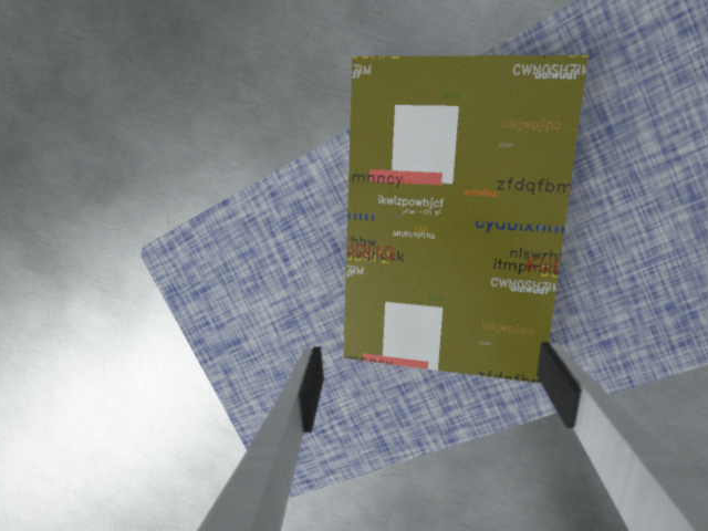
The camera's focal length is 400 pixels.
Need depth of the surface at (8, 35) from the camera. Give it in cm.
38.7 centimetres
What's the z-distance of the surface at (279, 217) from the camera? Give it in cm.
35.2 centimetres
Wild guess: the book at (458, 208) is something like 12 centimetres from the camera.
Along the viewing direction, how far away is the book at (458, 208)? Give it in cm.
29.2 centimetres
